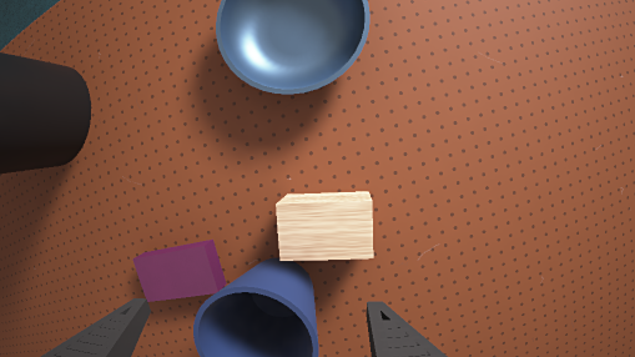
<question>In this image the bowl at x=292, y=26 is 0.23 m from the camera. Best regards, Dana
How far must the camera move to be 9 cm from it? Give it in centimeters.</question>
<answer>14 cm</answer>
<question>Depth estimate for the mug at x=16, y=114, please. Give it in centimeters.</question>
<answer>17.4 cm</answer>
